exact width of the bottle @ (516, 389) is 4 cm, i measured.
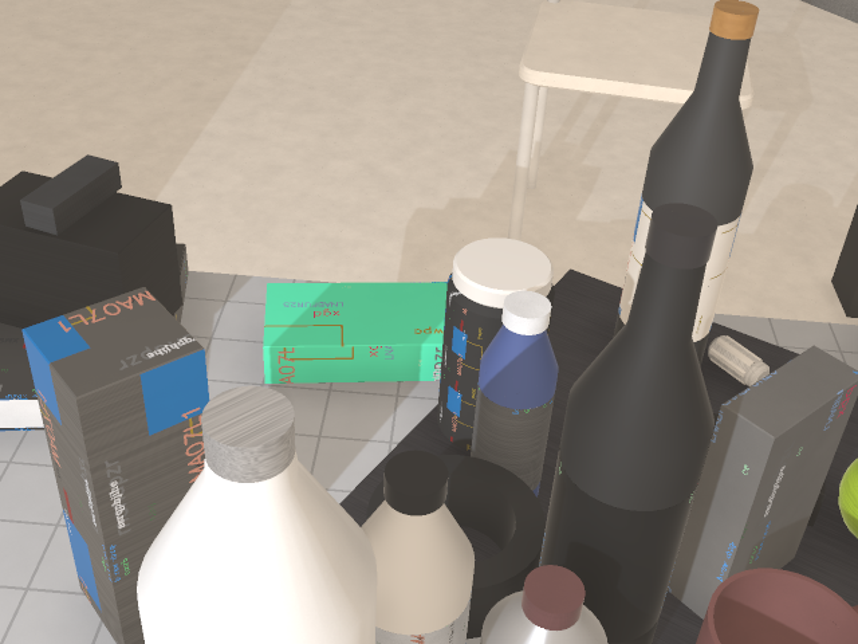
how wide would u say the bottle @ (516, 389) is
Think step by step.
Real size = 4.0 cm (from the question)
Answer: 4.0 cm
